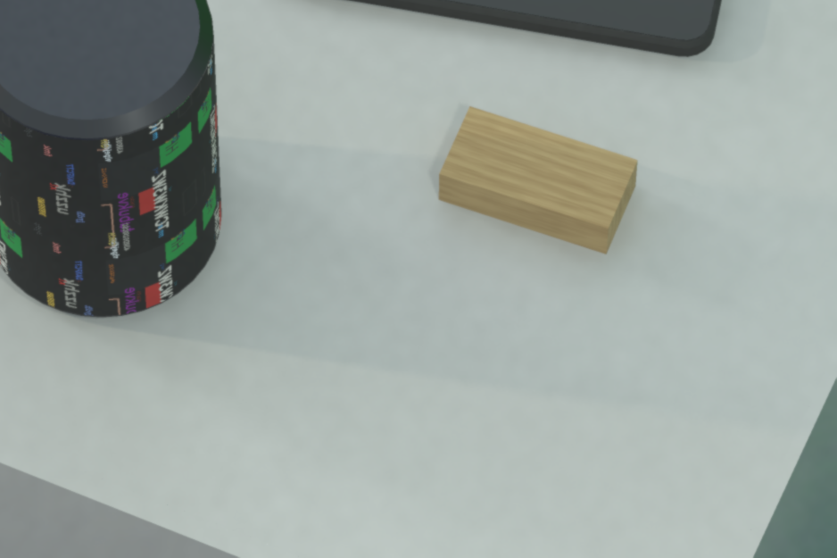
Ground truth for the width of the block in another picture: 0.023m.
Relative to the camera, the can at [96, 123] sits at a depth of 1.58m.
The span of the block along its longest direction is 0.06m.
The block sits 1.68m from the camera.
